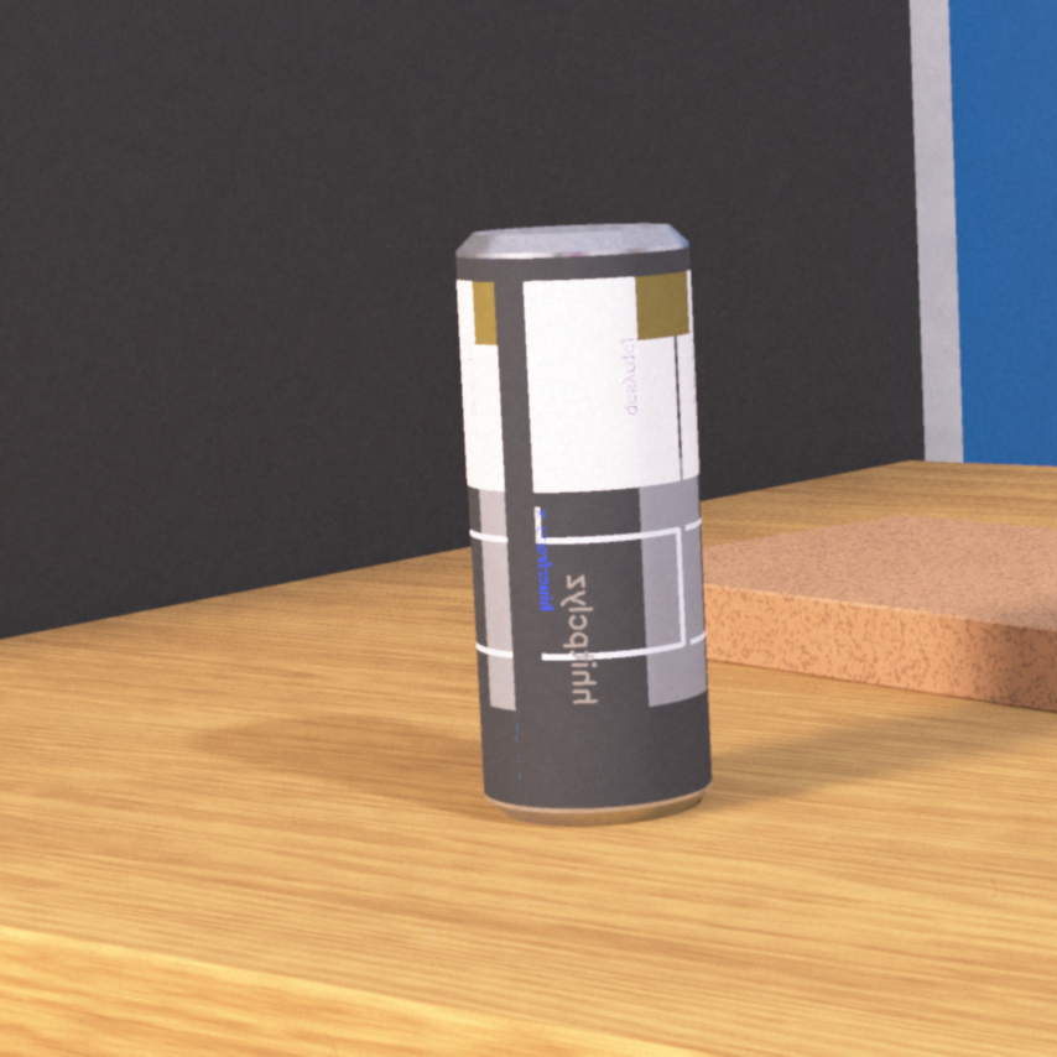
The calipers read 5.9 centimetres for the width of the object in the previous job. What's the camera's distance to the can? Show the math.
Actual size ≈ 5.2 cm
Edges: (471, 531), (700, 519)
Size in pixels = √((700 − 471)² + (531 − 519)²) = 229 px
Focal length ≈ 3280 px
Depth = focal length × actual size / size in pixels = 3280 × 5.2 / 229 = 74.5 cm
